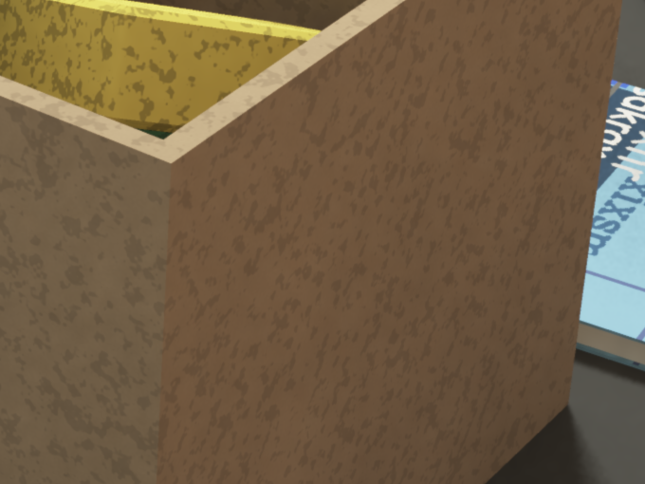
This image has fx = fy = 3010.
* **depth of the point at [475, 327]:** 74.7 cm.
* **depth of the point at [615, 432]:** 81.3 cm.
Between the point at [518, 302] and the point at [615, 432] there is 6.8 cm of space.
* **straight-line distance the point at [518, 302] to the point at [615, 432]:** 6.8 cm.
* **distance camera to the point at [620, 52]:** 102.7 cm.
